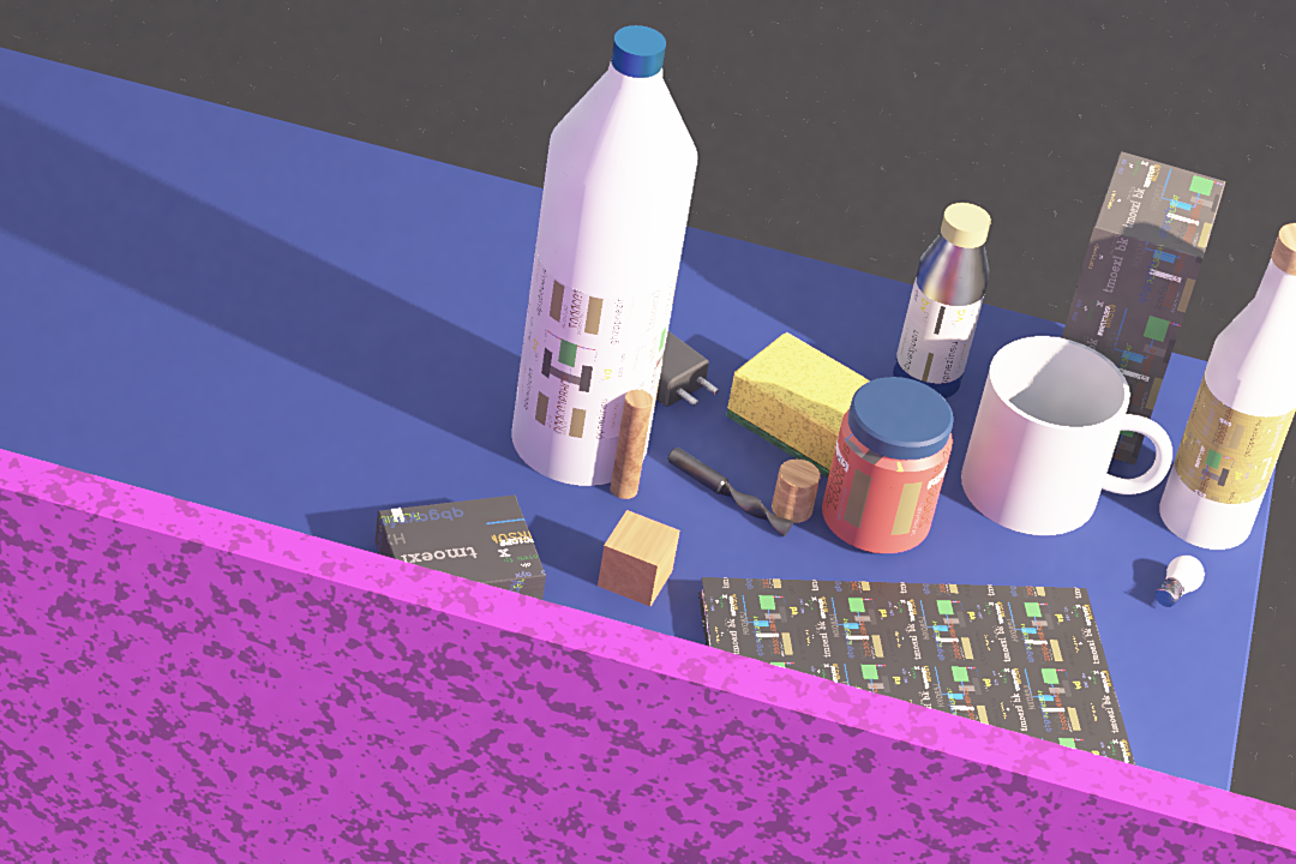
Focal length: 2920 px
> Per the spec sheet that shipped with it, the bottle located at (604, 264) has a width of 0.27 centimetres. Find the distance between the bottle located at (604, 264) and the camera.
173 centimetres.
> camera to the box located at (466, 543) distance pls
176 centimetres.
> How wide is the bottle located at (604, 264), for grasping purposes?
About 9 centimetres, going by the photo. Is 0.27 centimetres a typo?
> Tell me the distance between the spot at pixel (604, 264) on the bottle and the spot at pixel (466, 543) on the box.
19 centimetres.
